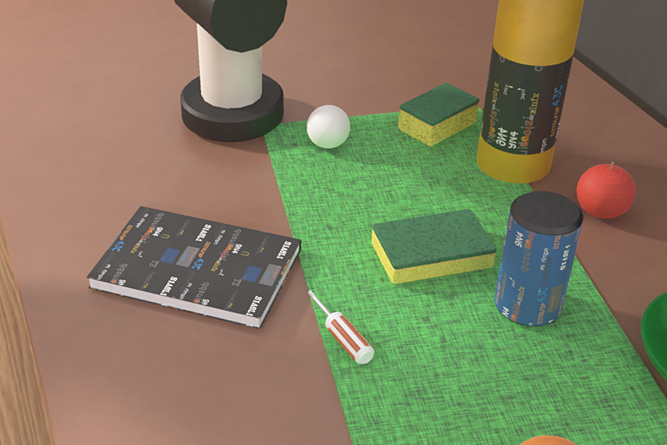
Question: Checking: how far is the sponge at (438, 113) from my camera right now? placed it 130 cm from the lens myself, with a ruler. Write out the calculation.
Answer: Distance from the camera = 130.0 cm, as given
No estimate is needed, so the answer is 130.0 cm.
